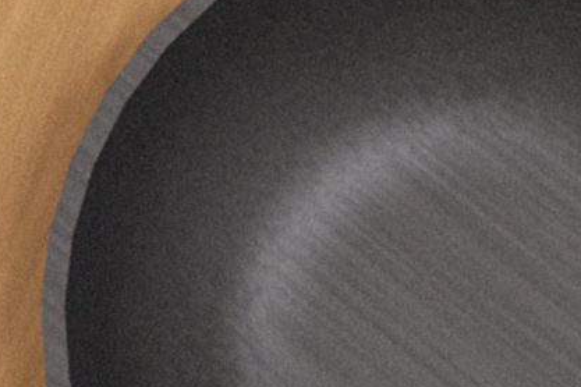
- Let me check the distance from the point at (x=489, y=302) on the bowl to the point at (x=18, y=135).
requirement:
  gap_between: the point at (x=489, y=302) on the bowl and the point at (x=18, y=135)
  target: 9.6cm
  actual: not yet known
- 6.9cm
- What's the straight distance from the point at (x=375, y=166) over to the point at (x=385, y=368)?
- 2.8cm
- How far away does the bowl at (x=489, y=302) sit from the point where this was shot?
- 44.5cm
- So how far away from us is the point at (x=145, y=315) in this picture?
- 43.4cm
